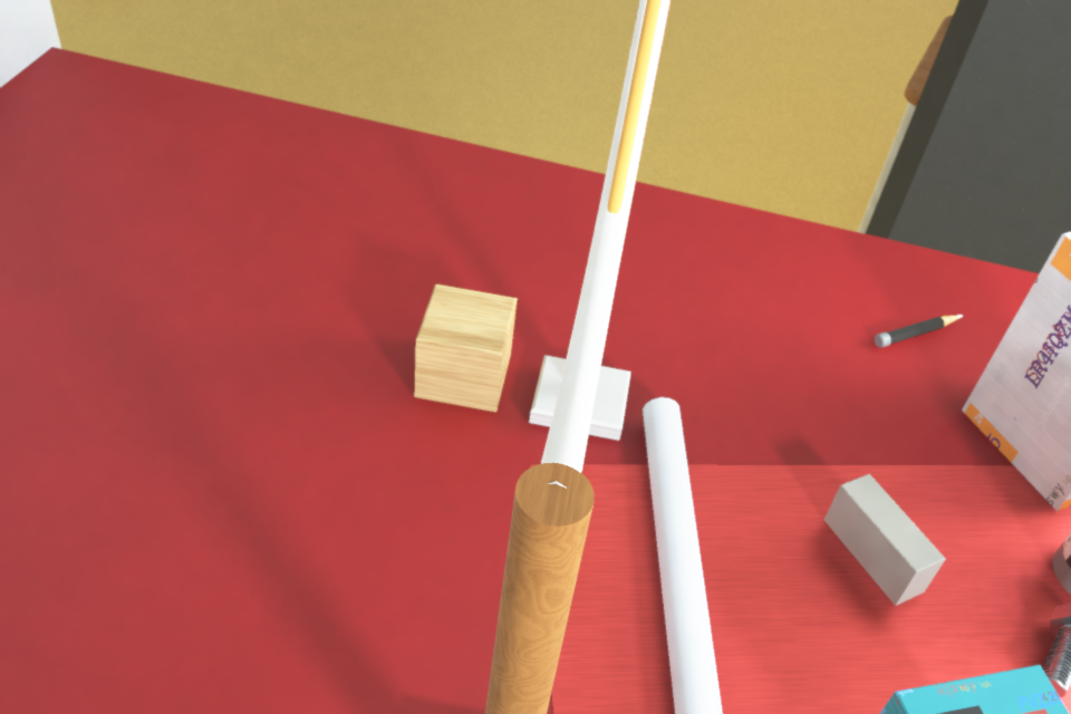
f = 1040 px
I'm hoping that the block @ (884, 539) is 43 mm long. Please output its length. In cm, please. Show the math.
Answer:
Distance from the camera ≈ 63.4 cm
Endpoints: (840, 486), (926, 588)
Apparent size = √((926 - 840)² + (588 - 486)²) = 133 px
True size = distance from the camera · apparent size / focal length = 63.4 · 133 / 1040 = 8.1 cm
